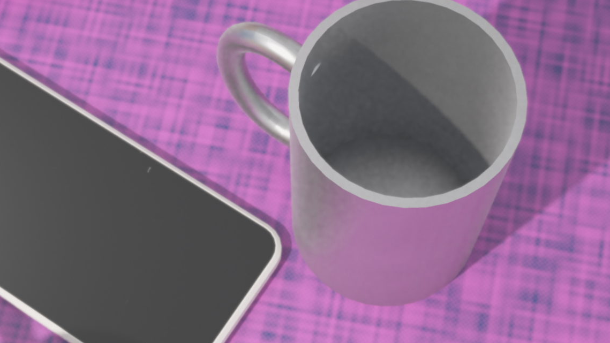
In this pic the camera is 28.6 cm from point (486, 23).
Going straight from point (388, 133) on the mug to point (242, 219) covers 5.3 cm.
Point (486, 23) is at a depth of 28.6 cm.
